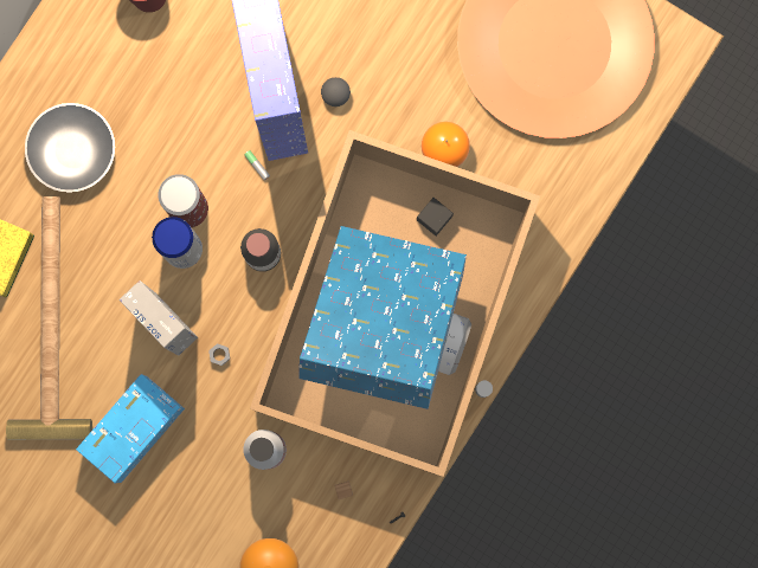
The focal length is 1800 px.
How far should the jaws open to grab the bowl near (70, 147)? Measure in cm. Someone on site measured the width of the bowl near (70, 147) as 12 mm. That 12 mm doesn't fit this picture. I'd estimate 12 centimetres.
